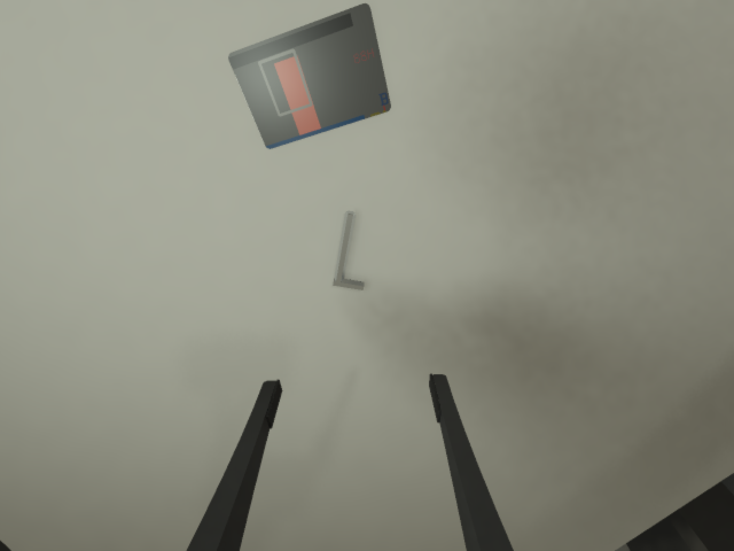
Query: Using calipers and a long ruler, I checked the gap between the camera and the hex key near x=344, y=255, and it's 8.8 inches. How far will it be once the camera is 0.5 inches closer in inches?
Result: 8.3 inches.
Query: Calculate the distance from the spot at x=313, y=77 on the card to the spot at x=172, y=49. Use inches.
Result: Approx. 3 inches.
